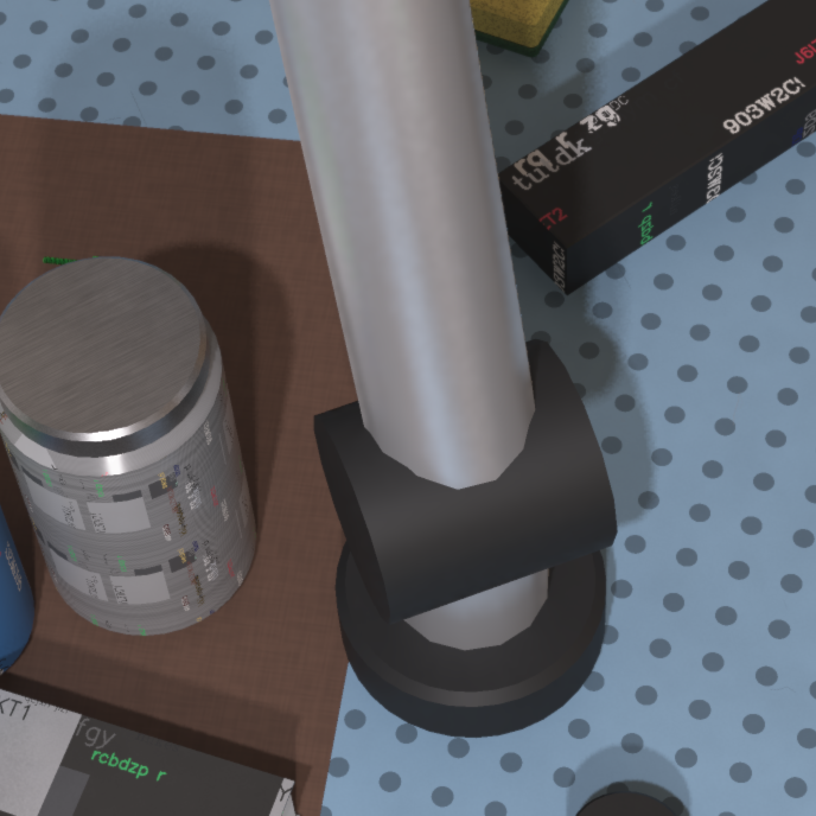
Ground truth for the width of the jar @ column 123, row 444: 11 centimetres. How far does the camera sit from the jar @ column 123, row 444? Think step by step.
Real size ≈ 11.0 cm (from the question)
Endpoints: (14, 473), (234, 418)
Size in the image = √((234 − 14)² + (473 − 418)²) = 227 px
Focal length ≈ 2640 px
Distance from the camera = focal length × real size ÷ size in the image = 2640 × 11.0 ÷ 227 = 127.9 cm
